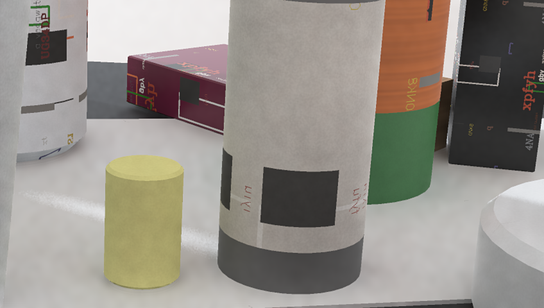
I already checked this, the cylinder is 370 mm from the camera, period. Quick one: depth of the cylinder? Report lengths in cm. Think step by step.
Distance from the camera = 37.0 cm, as given
So the depth is 37.0 cm.
